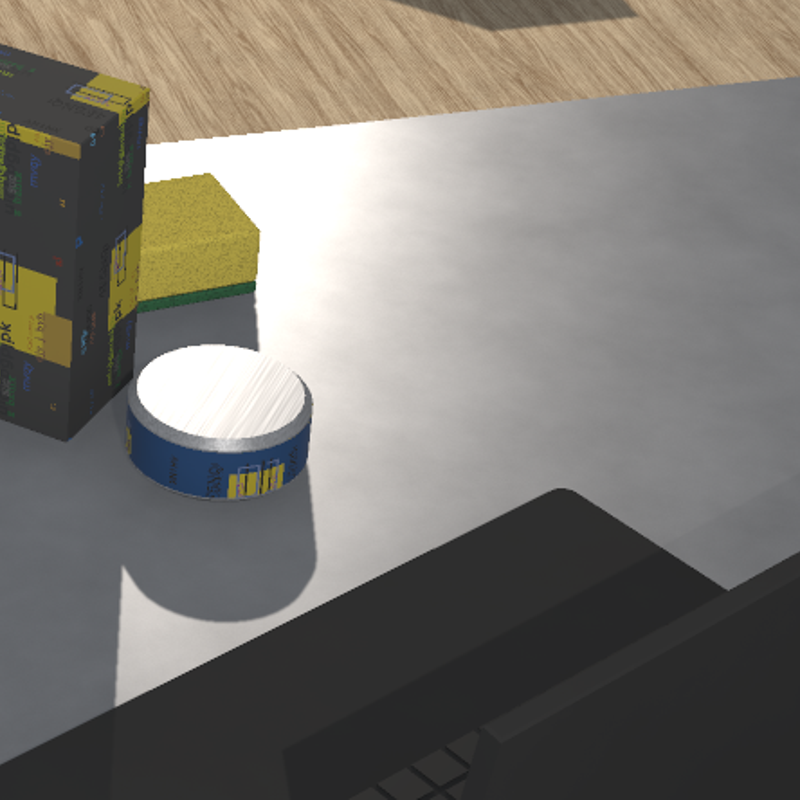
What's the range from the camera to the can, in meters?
1.3 m
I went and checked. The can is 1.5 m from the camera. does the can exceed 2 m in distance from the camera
no
